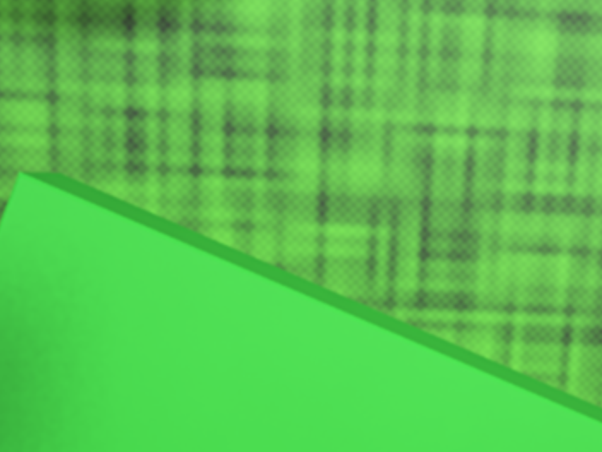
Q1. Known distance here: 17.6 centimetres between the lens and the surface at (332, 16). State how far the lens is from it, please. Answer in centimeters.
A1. 17.6 centimetres.

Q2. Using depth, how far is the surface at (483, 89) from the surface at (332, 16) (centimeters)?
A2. 4.1 centimetres.

